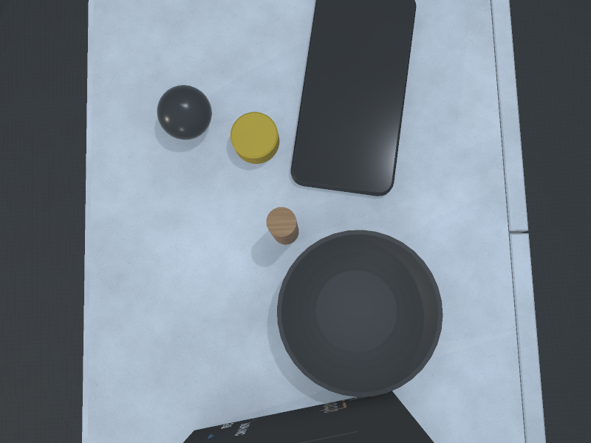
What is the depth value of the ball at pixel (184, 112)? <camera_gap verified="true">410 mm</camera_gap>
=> 410 mm.
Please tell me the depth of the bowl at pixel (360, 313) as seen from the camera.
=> 422 mm.
